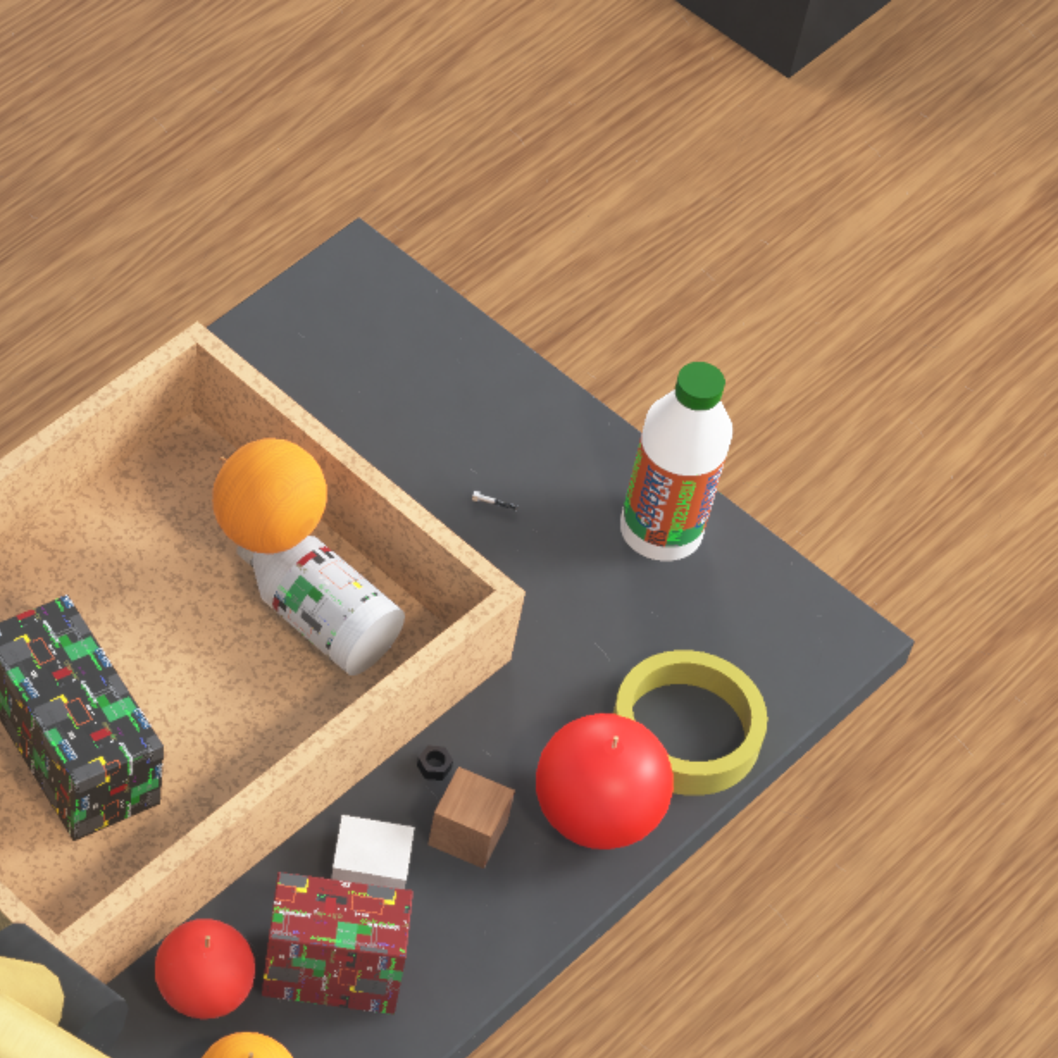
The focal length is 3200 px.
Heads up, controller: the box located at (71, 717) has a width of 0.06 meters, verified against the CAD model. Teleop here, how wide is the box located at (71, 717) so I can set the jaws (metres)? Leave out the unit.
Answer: 0.06
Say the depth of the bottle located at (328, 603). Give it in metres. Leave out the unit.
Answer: 1.54
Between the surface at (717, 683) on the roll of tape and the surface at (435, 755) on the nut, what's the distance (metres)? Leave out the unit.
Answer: 0.15
